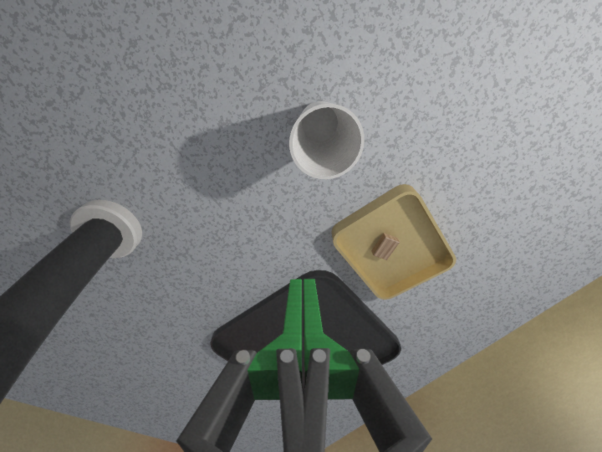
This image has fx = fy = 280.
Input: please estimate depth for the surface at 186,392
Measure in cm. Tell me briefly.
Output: About 65.6cm.
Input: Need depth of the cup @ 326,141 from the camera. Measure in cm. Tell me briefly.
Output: Approximately 35.7cm.
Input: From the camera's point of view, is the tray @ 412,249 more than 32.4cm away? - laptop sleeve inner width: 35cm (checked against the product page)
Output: Yes.
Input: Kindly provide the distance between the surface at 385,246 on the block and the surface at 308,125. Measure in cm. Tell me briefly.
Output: About 21cm, straight-line.
